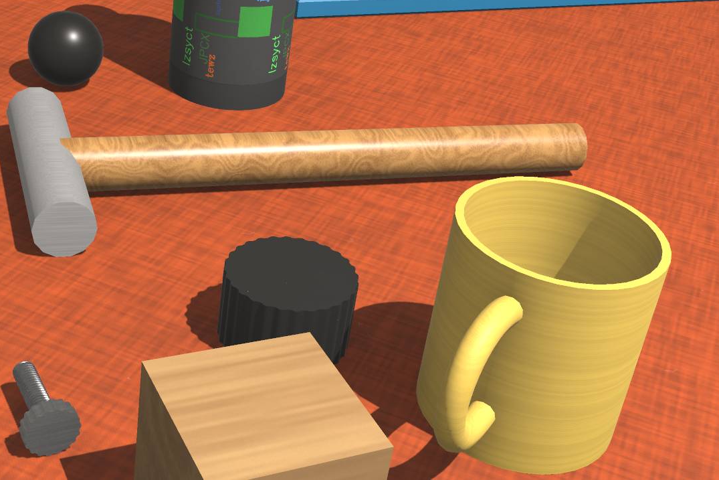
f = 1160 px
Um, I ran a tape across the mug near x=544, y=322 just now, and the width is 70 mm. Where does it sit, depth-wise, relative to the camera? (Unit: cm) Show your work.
Real size = 7.0 cm (as stated)
Edges: (436, 293), (638, 357)
Size in the image = sqrt((638 - 436)**2 + (357 - 293)**2) = 212 px
Distance from the camera = focal length * real size / size in the image = 1160 * 7.0 / 212 = 38.3 cm
